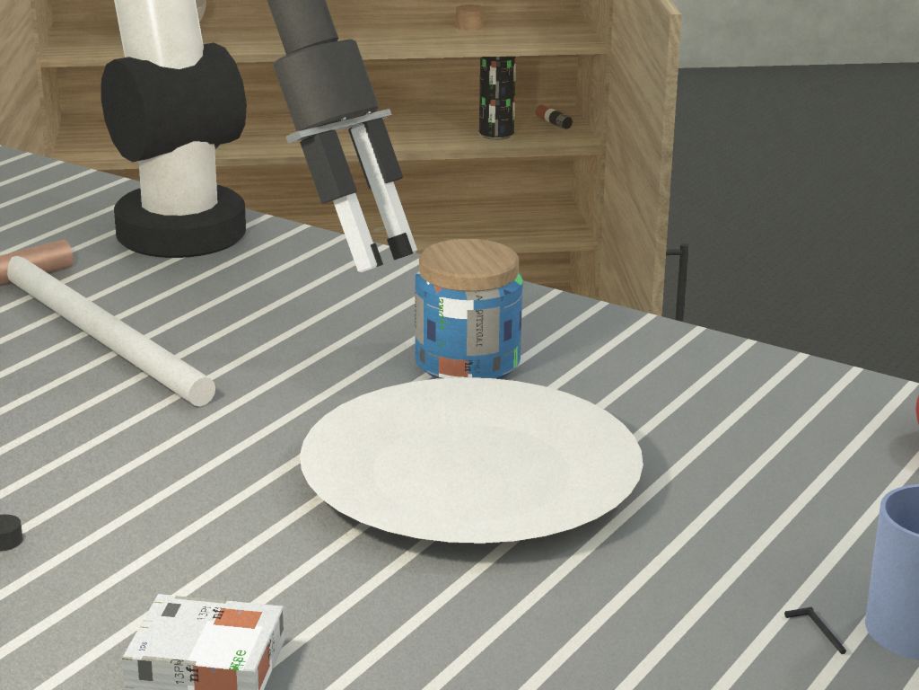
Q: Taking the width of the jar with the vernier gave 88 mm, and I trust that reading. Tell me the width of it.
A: 88 mm
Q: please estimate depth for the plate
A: 1324 mm
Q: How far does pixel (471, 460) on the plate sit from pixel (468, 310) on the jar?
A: 147 mm
